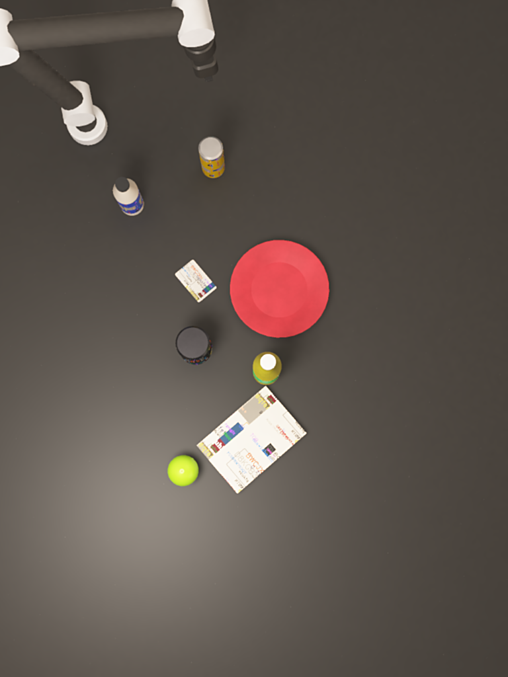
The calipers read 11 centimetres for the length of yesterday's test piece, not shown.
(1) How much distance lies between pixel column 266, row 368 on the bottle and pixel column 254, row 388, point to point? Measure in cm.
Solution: Estimated: 23 centimetres.
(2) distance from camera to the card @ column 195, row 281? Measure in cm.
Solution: It's about 190 centimetres away.
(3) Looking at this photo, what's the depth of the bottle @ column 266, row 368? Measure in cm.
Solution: Roughly 165 centimetres from the viewpoint.
